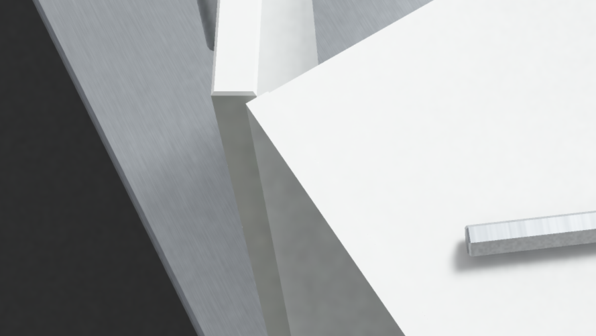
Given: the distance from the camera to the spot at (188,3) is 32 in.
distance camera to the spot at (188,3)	32 in.
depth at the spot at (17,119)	59.3 in.
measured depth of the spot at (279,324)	25.1 in.
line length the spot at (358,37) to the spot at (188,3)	3.8 in.
